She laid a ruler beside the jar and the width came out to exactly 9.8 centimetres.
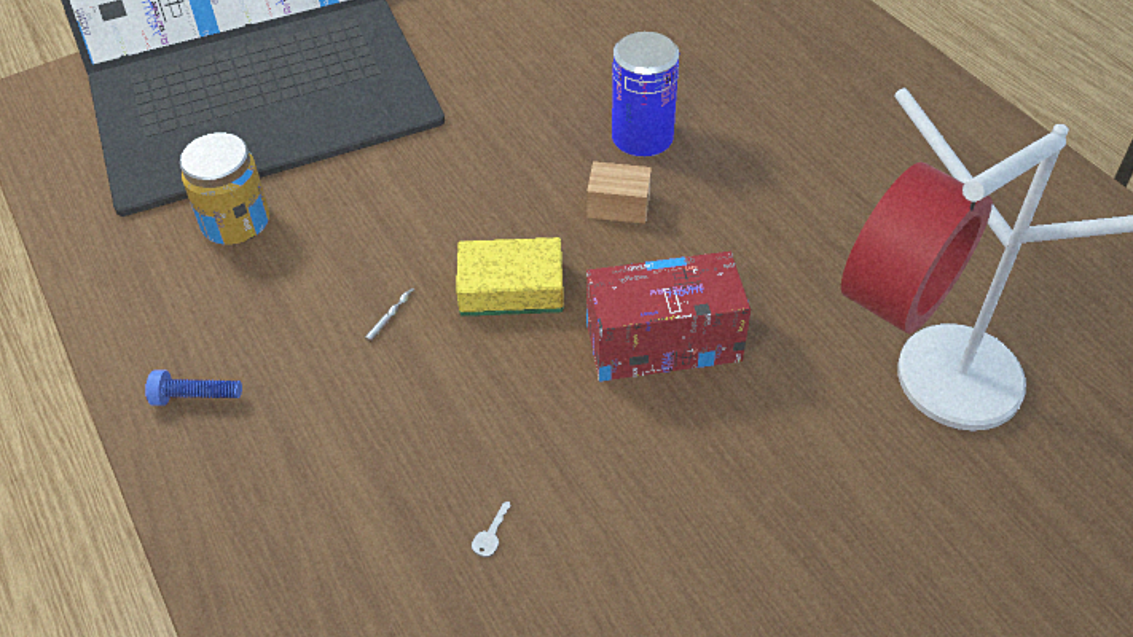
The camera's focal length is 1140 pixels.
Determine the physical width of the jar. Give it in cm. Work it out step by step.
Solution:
Real size ~ 9.8 cm, as given
So the width is 9.8 cm.
